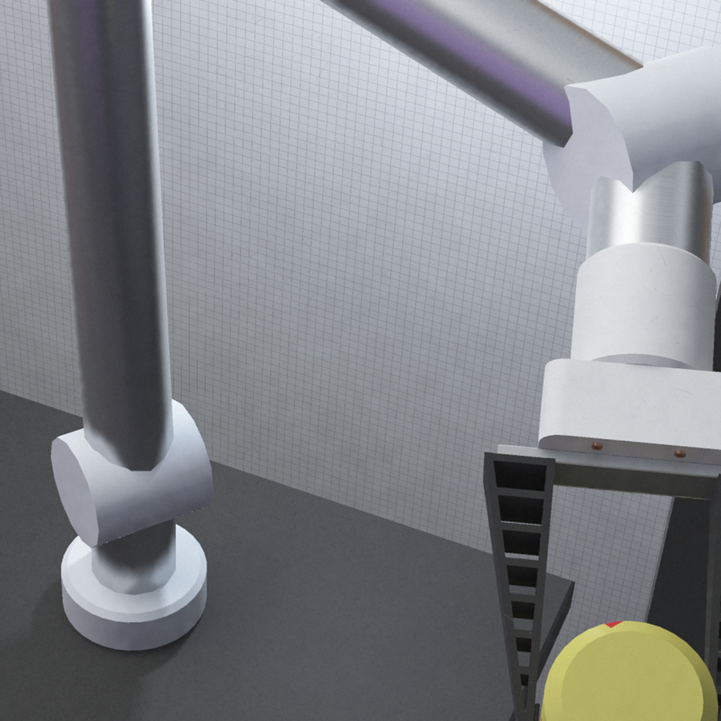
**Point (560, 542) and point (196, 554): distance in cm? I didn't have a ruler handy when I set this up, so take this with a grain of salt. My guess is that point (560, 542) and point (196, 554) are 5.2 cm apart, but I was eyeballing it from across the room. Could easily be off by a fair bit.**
59.1

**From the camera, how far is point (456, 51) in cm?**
93.1

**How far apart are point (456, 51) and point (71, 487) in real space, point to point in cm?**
44.2

